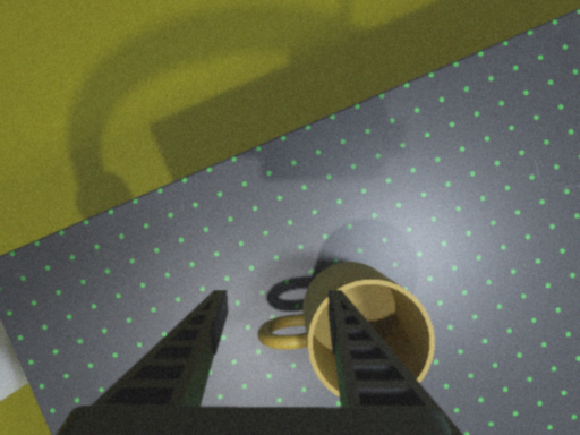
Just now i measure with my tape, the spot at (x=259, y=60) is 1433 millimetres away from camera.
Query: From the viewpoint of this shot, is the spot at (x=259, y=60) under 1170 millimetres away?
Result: No
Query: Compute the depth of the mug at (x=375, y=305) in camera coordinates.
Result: Roughly 478 millimetres
